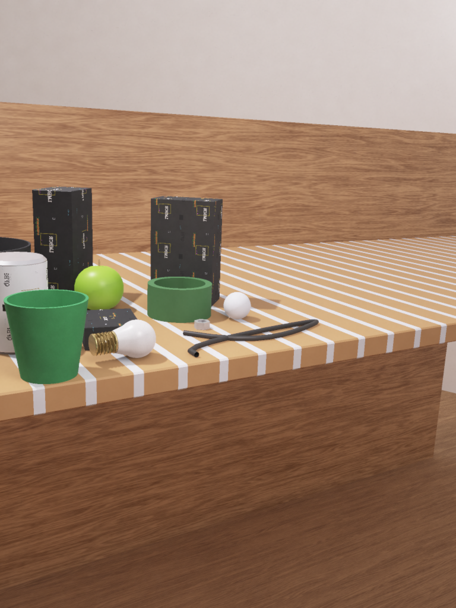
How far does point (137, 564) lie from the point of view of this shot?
Approx. 159.1 cm.
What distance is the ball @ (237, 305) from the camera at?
Approx. 88.4 cm.
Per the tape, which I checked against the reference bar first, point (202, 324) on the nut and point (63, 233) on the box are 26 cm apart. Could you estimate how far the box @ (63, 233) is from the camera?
Approx. 92.1 cm.
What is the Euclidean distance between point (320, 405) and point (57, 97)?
Approx. 301.1 cm.
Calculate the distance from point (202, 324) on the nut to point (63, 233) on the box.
26 cm.
